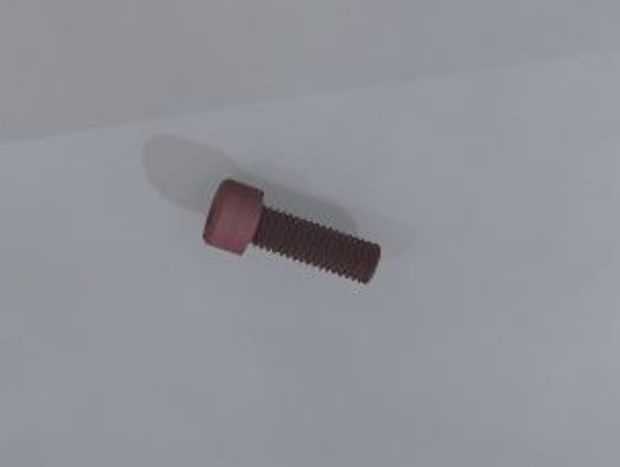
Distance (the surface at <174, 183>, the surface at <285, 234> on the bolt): 28 mm
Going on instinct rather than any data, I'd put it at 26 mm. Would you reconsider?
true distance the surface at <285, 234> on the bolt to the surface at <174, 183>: 28 mm
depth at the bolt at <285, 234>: 256 mm
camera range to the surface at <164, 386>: 286 mm
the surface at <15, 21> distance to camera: 242 mm
